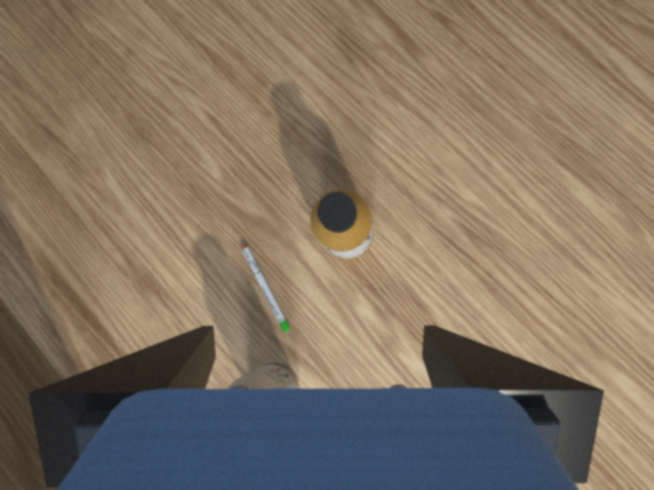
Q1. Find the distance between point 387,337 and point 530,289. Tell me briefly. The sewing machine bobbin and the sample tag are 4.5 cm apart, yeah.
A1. Around 14.4 cm.

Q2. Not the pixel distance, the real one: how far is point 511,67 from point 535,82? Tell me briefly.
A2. About 2.8 cm apart.

